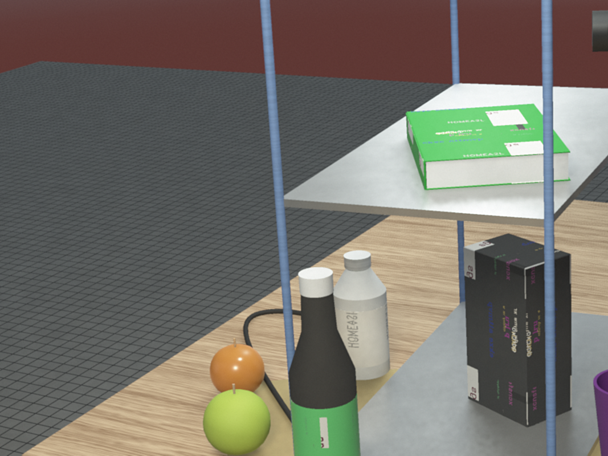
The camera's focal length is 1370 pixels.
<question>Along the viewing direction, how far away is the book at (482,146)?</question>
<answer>1249 millimeters</answer>
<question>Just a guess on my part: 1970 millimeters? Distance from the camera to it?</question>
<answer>1249 millimeters</answer>
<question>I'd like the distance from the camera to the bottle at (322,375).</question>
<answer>1194 millimeters</answer>
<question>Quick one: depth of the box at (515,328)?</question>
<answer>1355 millimeters</answer>
